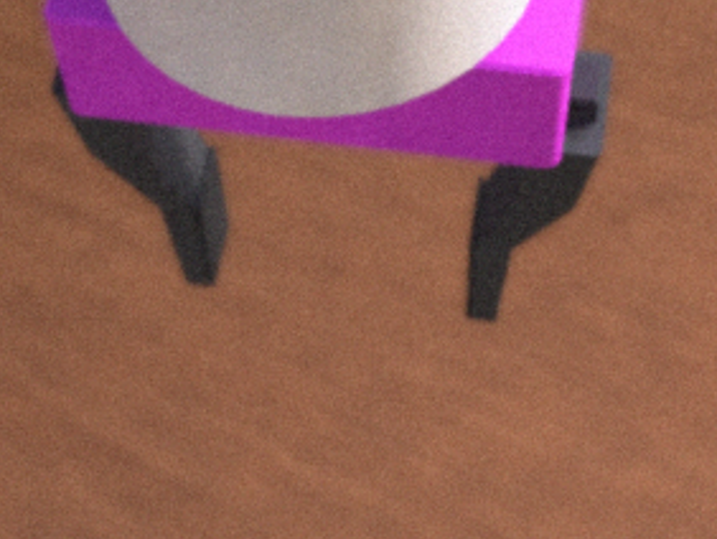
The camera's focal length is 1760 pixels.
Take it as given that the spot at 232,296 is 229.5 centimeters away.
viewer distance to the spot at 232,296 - 229.5 centimeters.
